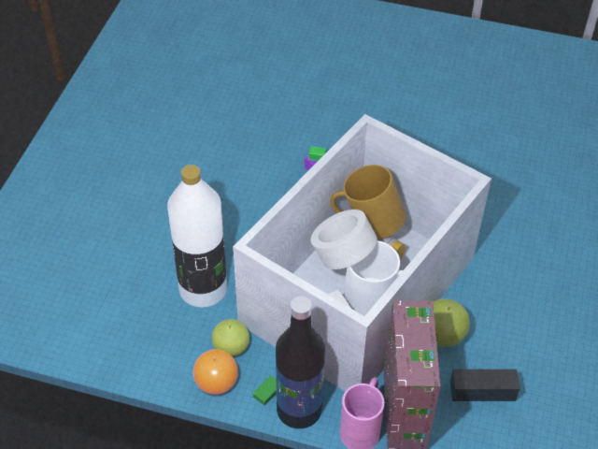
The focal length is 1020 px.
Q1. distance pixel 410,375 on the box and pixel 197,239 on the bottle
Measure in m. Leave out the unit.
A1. 0.4

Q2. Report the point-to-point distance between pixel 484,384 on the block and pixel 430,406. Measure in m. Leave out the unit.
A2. 0.2

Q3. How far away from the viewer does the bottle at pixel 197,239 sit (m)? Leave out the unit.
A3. 1.7

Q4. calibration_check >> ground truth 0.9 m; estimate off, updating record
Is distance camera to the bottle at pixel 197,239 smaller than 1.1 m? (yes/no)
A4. yes

